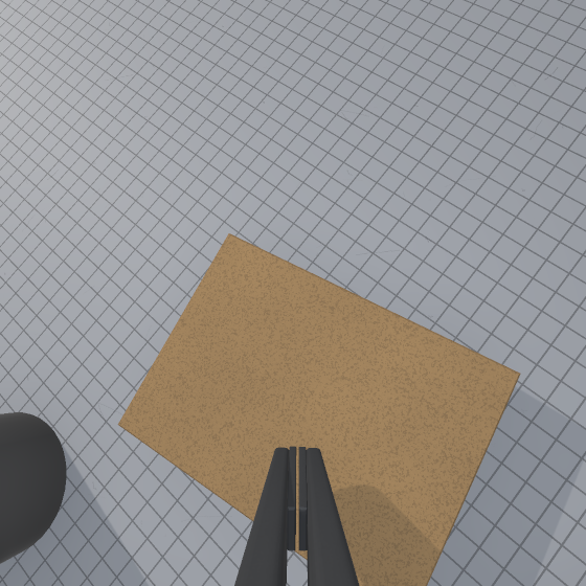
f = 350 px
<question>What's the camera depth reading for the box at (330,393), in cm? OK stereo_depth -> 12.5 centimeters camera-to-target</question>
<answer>12.5</answer>
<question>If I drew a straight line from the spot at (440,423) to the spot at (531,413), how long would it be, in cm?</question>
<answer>4.6</answer>
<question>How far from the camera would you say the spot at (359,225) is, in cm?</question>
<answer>16.3</answer>
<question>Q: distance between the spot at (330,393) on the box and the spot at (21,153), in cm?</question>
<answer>22.9</answer>
